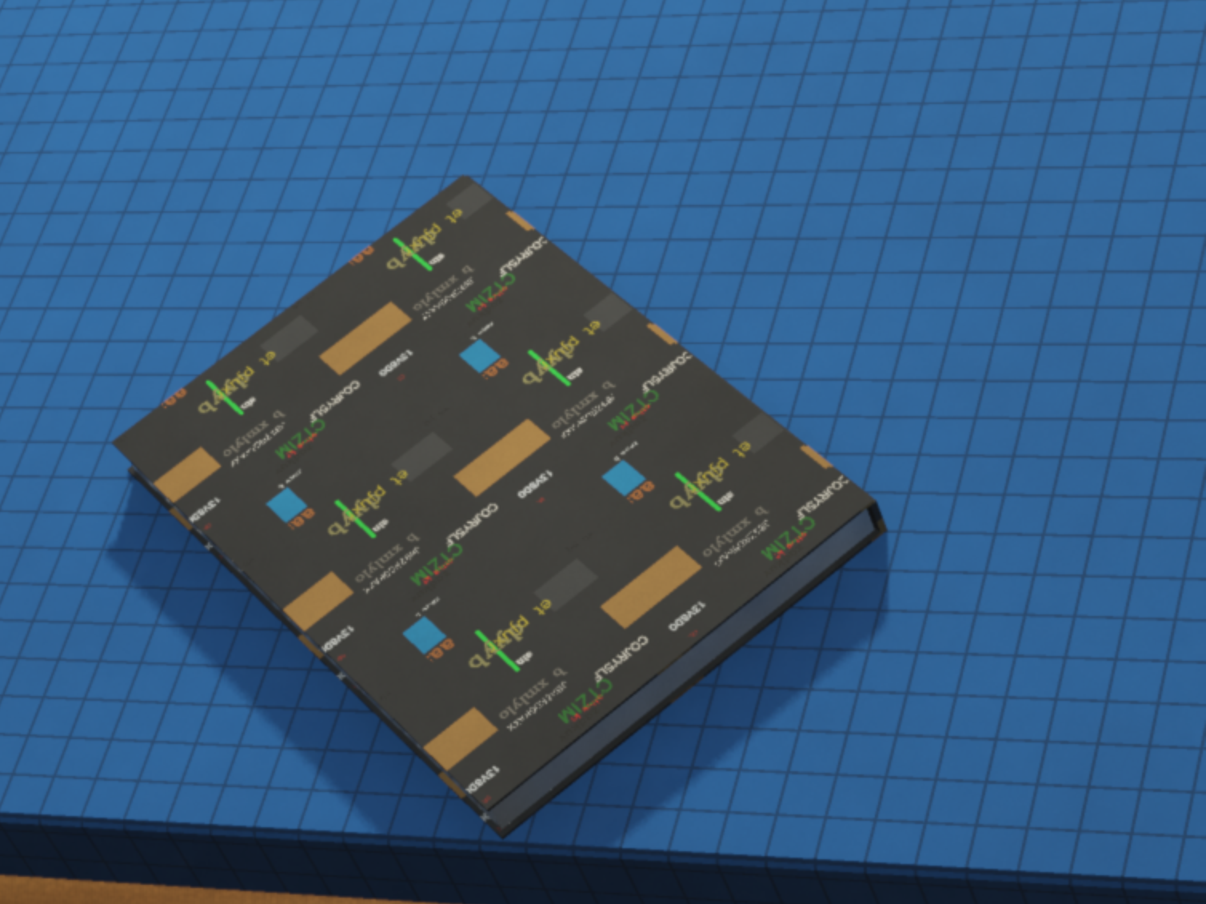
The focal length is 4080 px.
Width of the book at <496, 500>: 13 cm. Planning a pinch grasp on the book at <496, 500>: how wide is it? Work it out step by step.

True size ~ 13.0 cm (from the question)
Answer: 13.0 cm
